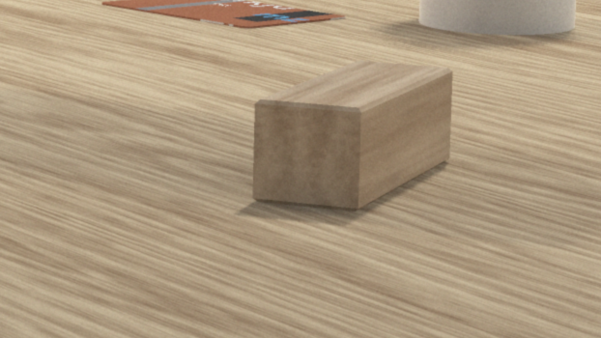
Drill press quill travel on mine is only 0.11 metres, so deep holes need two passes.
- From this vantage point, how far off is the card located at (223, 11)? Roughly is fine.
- Approximately 1.03 metres
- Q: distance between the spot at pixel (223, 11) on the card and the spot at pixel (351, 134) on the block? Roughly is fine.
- Approximately 0.38 metres
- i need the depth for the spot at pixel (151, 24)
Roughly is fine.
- Approximately 0.99 metres
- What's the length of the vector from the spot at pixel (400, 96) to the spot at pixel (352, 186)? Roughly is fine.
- Approximately 0.04 metres
